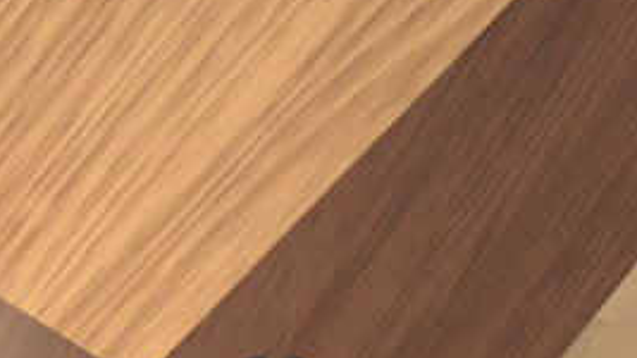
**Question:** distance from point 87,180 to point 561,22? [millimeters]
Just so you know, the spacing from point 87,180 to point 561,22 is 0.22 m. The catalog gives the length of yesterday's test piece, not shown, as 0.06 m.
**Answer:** 220 mm

